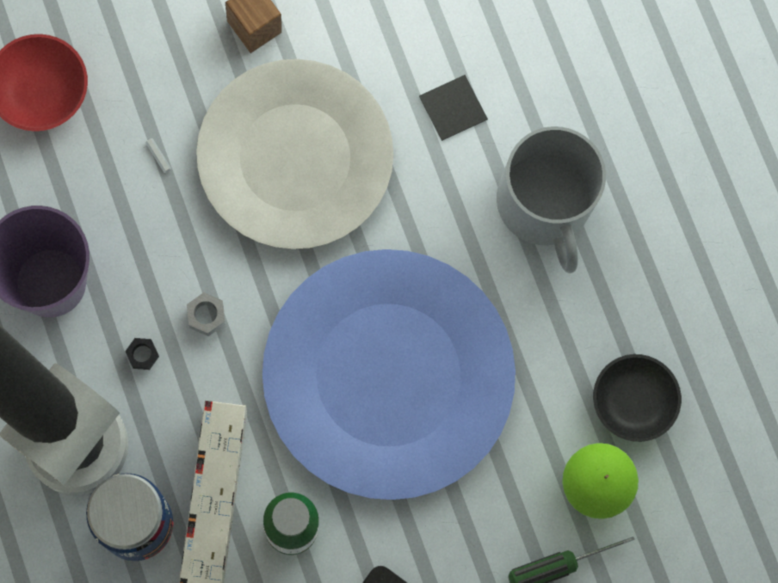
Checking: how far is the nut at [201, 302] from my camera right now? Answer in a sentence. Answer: It's 177 centimeters away.
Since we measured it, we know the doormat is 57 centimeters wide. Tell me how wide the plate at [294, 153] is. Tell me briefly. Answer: About 18 centimeters across.
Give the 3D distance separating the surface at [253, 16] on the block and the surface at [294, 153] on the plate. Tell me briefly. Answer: Around 13 centimeters.
